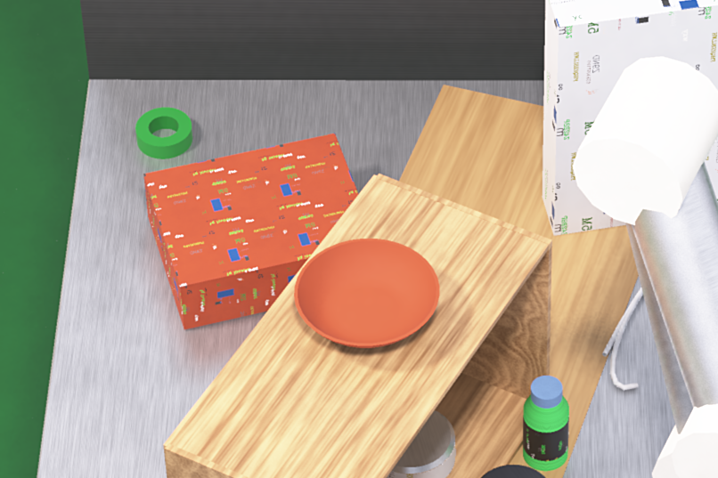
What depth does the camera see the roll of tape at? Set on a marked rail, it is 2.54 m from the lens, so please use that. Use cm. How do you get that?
Depth ≈ 254.0 cm (as stated)
So the depth is 254.0 cm.
